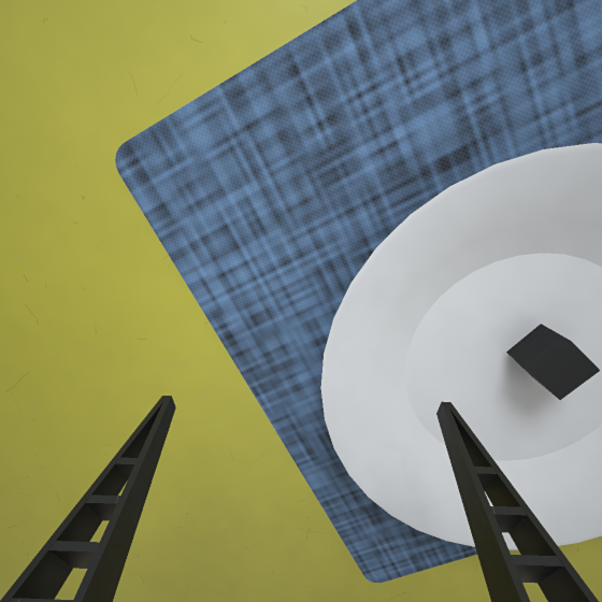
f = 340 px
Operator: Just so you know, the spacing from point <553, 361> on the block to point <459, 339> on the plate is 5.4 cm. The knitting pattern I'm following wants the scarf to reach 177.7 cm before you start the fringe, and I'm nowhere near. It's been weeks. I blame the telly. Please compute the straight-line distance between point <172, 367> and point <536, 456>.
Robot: I get 29.2 cm.
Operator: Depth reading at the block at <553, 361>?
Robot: The camera is 21 cm from the block at <553, 361>.
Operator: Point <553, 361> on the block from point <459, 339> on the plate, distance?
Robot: The stated value is 5.4 cm.
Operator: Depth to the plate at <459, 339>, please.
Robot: The camera is 23.9 cm from the plate at <459, 339>.
